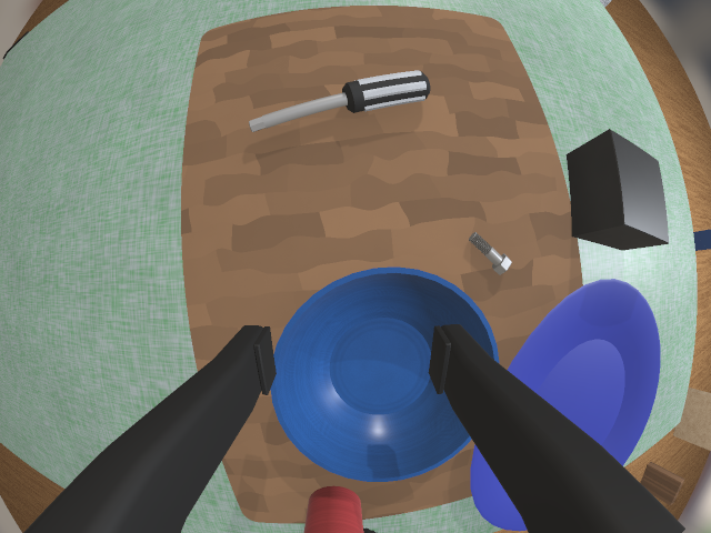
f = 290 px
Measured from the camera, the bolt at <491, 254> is 178 mm away.
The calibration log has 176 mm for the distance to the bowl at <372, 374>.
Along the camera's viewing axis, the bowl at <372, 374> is 176 mm out.
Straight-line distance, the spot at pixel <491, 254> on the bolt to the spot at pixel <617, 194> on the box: 108 mm.
